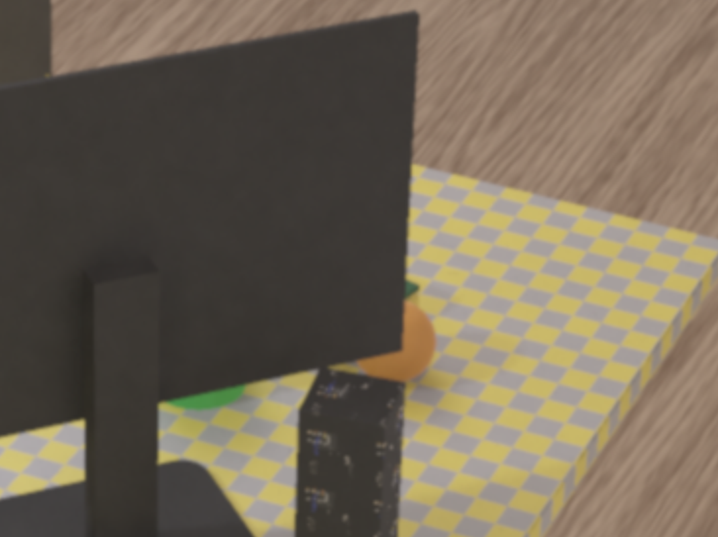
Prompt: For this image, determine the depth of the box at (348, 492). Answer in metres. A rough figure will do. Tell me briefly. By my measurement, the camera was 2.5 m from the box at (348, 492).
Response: The box at (348, 492) sits 2.5 m from the camera.

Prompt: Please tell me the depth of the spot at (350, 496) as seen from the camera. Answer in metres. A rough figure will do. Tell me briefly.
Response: The distance between the lens and the spot at (350, 496) is 2.5 m.

